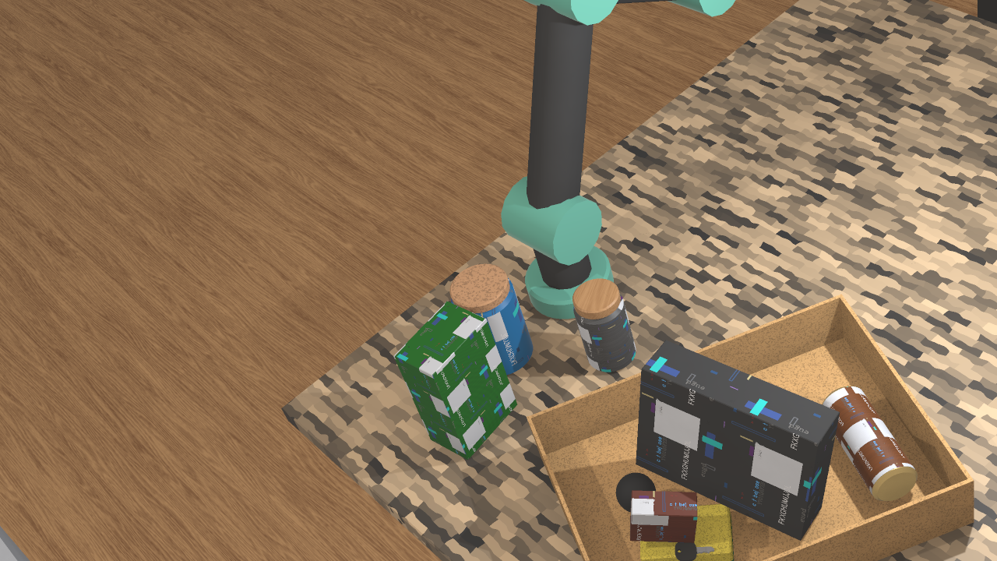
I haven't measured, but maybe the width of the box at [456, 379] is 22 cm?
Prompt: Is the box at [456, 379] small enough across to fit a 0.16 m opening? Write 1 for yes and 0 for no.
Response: 1

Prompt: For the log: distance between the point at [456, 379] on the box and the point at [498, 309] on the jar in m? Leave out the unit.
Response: 0.12

